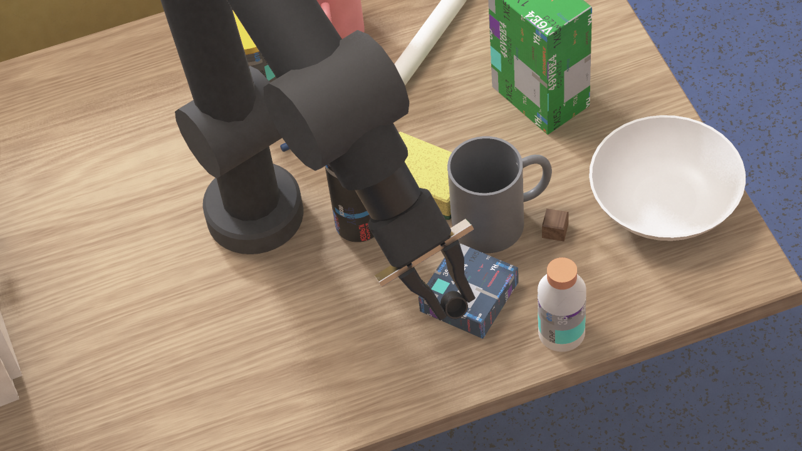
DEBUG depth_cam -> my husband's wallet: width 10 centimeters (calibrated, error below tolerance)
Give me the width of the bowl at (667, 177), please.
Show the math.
Depth ~ 186.3 cm
Endpoints: (589, 177), (745, 177)
Apparent span = 745 - 589 = 156 px
Focal length ~ 1720 px
True span = depth * apparent span / focal length = 186.3 * 156 / 1720 = 16.9 cm
